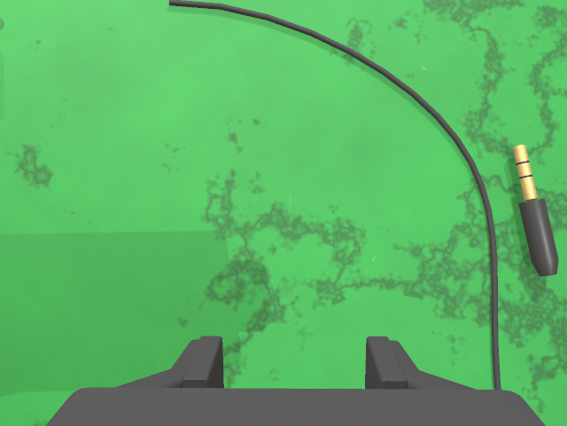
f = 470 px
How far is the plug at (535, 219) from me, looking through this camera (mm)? 242 millimetres
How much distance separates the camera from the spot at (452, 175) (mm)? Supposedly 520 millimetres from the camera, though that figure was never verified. 254 millimetres
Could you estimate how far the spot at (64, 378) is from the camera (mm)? 234 millimetres
